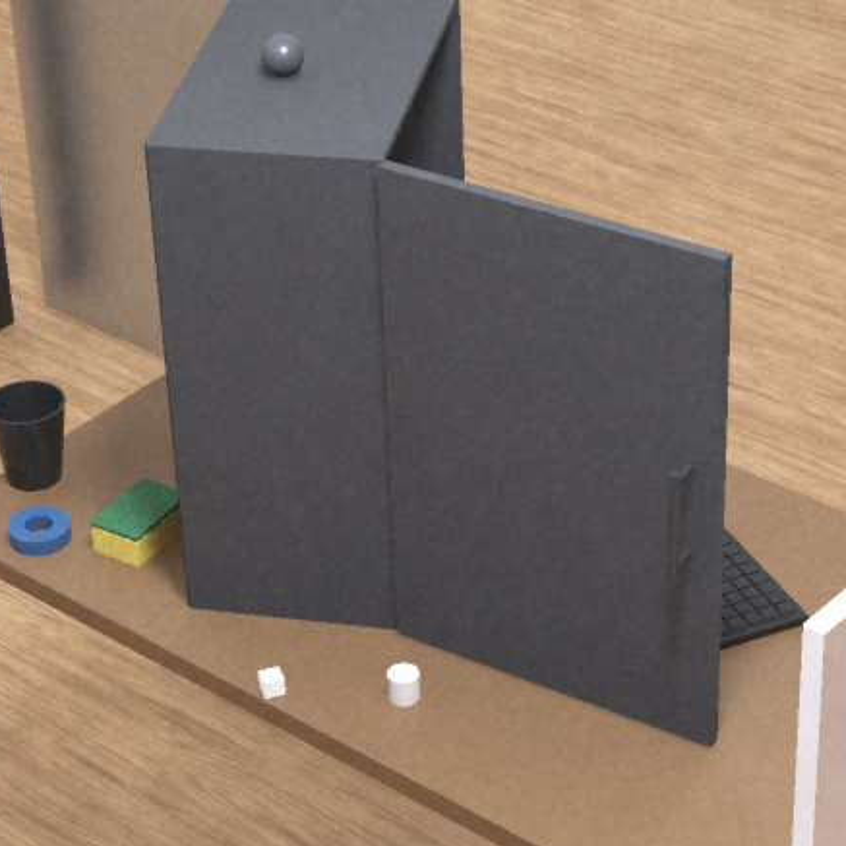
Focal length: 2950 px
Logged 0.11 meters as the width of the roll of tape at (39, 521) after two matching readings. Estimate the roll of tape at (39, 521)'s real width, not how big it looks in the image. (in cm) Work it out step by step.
True size ≈ 11.0 cm, as given
Answer: 11.0 cm
